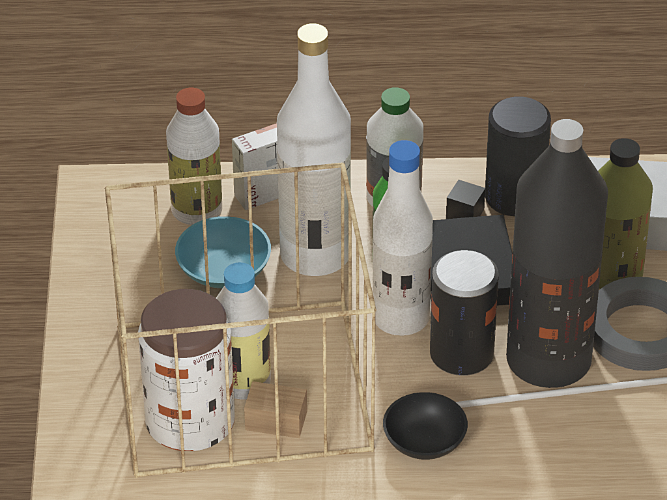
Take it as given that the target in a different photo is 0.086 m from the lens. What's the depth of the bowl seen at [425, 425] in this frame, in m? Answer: The range from the camera to the bowl seen at [425, 425] is 2.53 m.
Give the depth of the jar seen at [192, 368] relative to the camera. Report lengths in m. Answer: The range from the camera to the jar seen at [192, 368] is 2.42 m.
